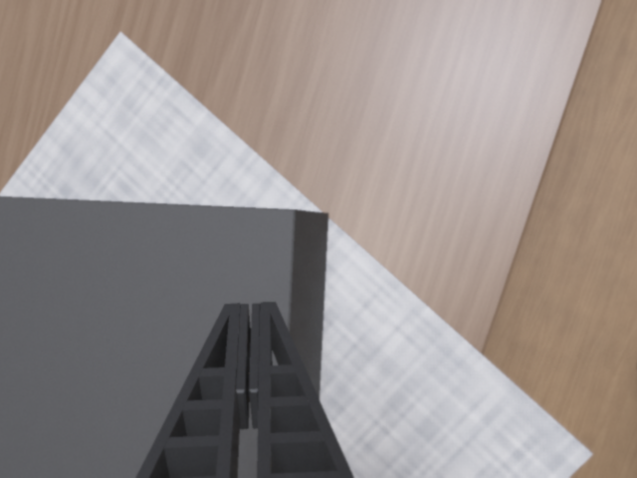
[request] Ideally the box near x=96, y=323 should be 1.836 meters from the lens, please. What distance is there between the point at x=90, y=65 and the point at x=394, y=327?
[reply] The distance is about 0.256 meters.
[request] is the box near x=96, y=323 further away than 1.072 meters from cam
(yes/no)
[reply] no
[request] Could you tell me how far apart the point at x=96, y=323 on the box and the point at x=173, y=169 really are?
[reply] The distance is about 0.122 meters.
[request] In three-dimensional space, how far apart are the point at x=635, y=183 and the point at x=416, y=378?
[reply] About 0.769 meters.
